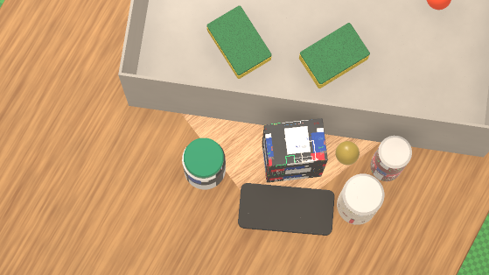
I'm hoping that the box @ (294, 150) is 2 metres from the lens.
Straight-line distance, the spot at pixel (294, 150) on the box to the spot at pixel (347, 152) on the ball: 0.15 metres.
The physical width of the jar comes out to 0.07 metres.
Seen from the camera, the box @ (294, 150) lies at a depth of 2.11 metres.
